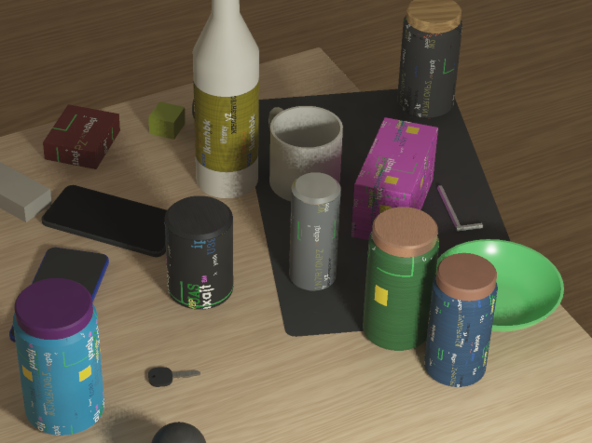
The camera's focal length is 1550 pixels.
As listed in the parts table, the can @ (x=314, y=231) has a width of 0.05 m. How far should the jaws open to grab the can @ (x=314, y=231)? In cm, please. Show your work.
Physical span: about 5.0 cm (as stated)
Answer: 5.0 cm
